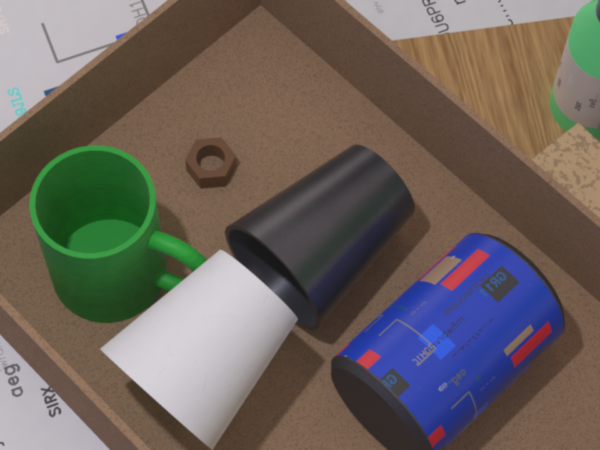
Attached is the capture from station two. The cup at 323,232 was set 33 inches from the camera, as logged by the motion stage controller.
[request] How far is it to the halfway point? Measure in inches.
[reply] 16.5 inches.
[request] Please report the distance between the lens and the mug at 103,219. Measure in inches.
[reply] 35.8 inches.
